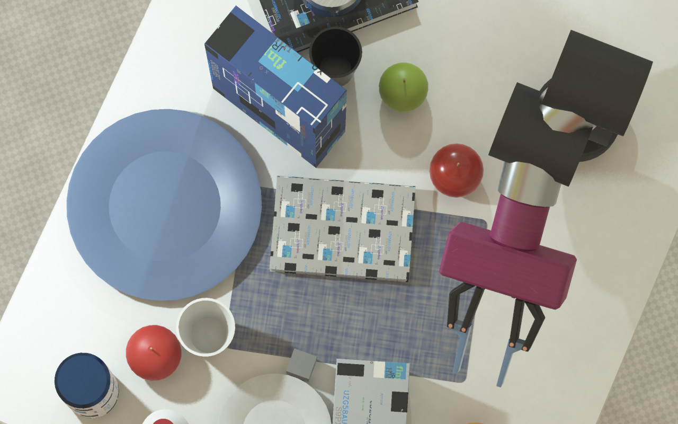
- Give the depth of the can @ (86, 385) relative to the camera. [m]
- 2.73 metres
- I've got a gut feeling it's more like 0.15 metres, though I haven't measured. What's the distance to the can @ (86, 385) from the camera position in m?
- 2.73 metres
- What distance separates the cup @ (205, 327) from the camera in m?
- 2.87 metres
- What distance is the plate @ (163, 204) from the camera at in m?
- 2.9 metres
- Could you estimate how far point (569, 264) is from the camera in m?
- 2.48 metres
